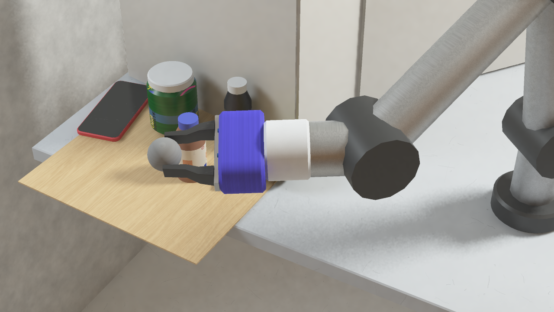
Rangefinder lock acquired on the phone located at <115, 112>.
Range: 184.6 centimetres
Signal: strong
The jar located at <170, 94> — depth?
That's 173.2 centimetres.
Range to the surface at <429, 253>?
That's 153.9 centimetres.
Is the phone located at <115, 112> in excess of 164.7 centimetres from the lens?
Yes
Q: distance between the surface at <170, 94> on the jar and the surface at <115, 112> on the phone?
I get 17.3 centimetres.
